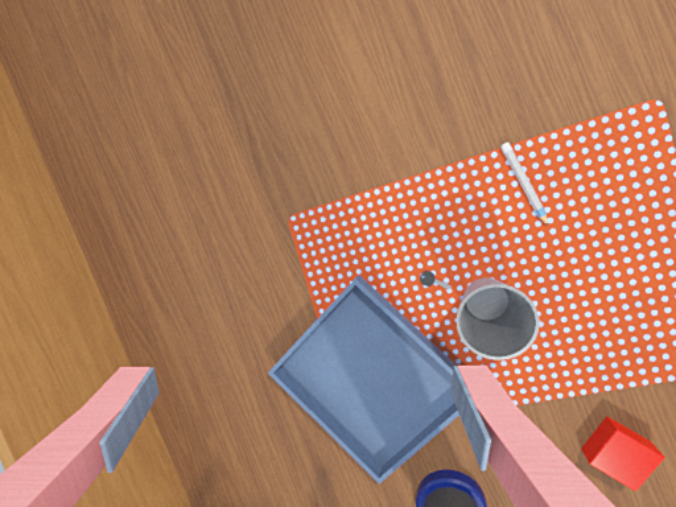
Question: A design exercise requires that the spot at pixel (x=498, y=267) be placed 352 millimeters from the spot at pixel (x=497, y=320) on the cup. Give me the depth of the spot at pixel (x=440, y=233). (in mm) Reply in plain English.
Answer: The z-distance from the camera to the spot at pixel (x=440, y=233) is 497 millimeters.

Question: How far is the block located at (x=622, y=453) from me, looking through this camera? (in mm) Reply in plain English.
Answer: The camera sees the block located at (x=622, y=453) at a depth of 452 millimeters.

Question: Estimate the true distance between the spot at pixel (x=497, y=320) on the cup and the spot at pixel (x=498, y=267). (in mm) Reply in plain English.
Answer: The Euclidean distance from the spot at pixel (x=497, y=320) on the cup to the spot at pixel (x=498, y=267) measures 63 millimeters.

